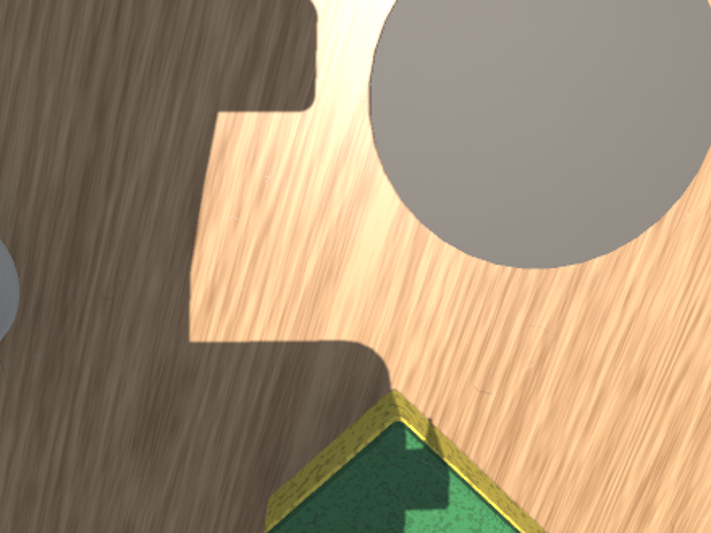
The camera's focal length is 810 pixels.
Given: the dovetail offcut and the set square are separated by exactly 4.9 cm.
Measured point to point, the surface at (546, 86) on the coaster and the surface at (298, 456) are 14 cm apart.
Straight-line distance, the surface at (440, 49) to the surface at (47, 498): 19 cm.
